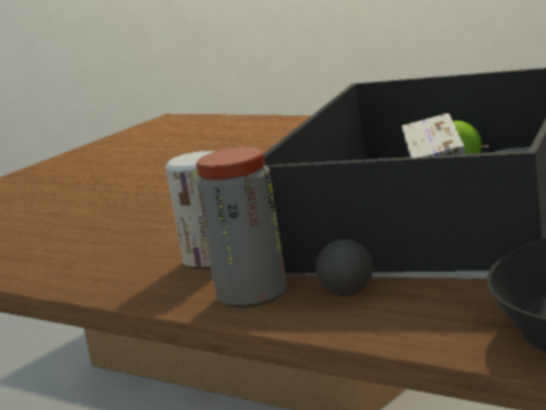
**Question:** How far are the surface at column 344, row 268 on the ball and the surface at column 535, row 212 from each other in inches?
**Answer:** 7.5 in.

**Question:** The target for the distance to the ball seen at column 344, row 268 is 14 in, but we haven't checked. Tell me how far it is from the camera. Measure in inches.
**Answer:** 44.5 in.

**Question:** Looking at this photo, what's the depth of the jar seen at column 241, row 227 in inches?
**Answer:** 44.9 in.

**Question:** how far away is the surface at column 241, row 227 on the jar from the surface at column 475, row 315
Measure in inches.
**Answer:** 9.6 in.

